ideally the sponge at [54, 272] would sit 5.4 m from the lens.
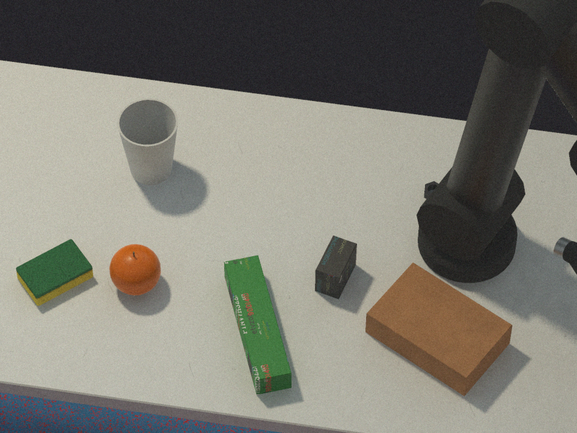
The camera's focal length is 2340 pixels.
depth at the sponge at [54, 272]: 3.36 m
